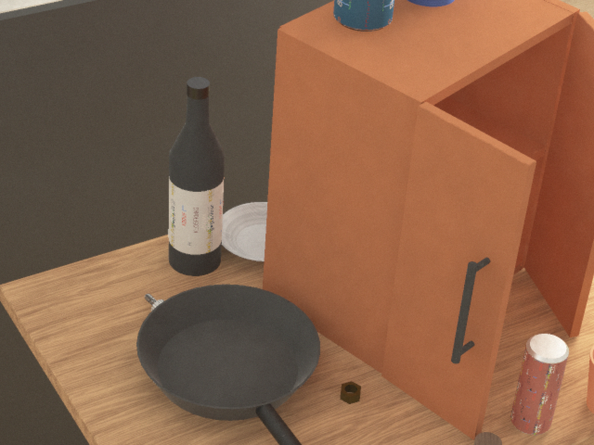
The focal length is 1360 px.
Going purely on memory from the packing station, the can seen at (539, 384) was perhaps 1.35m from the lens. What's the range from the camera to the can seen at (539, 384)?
1.69m
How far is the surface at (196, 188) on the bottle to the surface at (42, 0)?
1.57m
